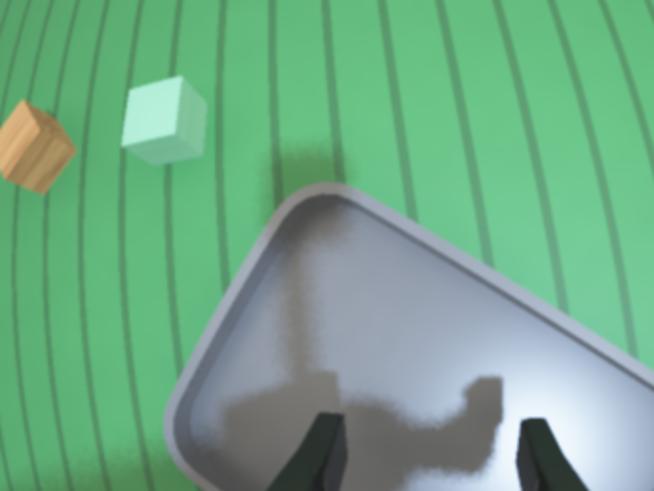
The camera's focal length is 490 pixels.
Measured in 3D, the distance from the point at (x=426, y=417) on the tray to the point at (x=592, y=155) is 15.4cm.
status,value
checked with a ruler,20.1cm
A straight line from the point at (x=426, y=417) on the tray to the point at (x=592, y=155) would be 20.1cm long.
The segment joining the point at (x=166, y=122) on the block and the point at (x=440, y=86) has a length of 18.3cm.
